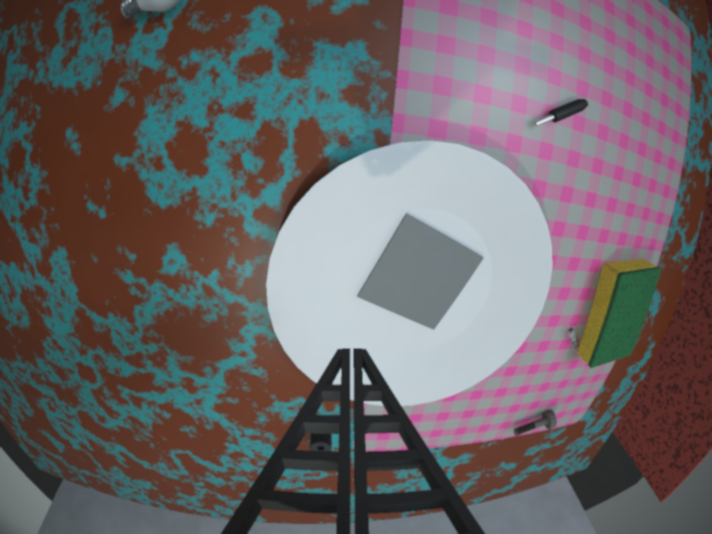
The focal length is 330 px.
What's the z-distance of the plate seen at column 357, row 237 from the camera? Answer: It's about 22.1 centimetres away.
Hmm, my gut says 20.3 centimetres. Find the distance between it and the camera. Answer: Estimated at 22.1 centimetres.
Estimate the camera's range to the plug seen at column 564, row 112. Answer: 18.6 centimetres, roughly.
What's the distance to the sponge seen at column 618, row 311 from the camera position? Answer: Its depth is about 23.9 centimetres.
